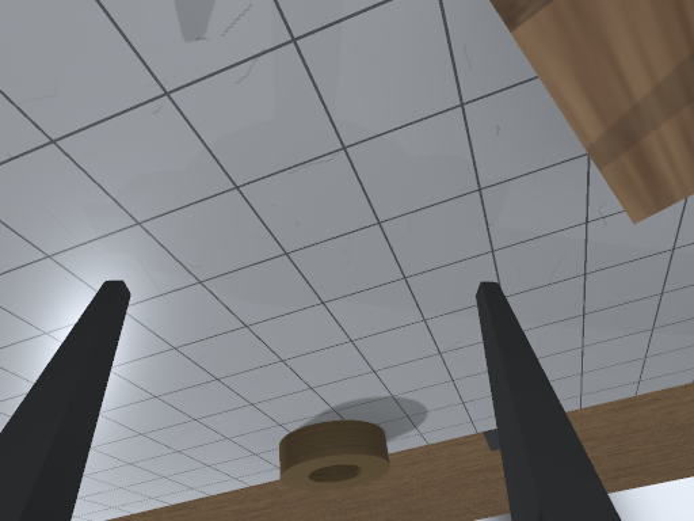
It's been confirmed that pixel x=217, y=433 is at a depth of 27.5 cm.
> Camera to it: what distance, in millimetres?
Depth: 275 mm.
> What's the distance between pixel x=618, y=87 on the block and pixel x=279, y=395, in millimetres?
199 mm
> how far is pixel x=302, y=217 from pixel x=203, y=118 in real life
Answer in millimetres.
Straight line: 43 mm.
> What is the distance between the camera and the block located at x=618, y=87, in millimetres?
The camera is 98 mm from the block located at x=618, y=87.
